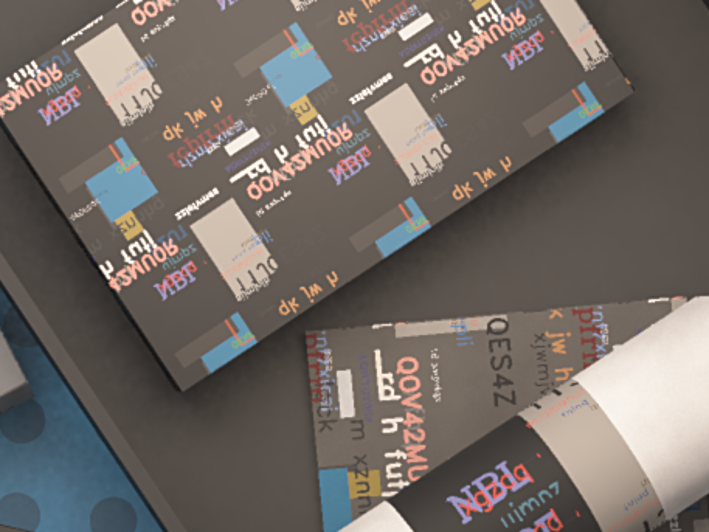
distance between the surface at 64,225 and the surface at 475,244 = 0.22 m
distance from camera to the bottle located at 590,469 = 2.97 m
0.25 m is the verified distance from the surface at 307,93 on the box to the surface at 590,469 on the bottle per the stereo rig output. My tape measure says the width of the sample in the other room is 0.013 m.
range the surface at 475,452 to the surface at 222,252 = 0.17 m
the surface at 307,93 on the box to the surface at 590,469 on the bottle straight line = 0.25 m
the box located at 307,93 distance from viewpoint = 3.08 m
